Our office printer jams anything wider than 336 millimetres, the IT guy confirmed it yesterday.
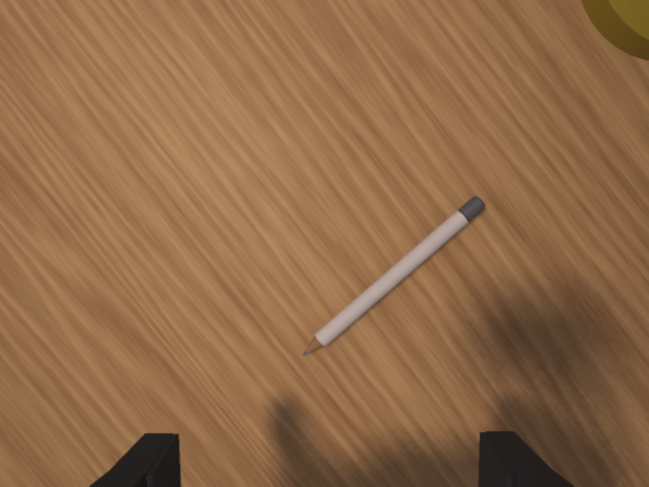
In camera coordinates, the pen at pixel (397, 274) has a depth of 231 millimetres.
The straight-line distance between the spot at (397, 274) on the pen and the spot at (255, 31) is 137 millimetres.
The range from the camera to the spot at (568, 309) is 239 millimetres.
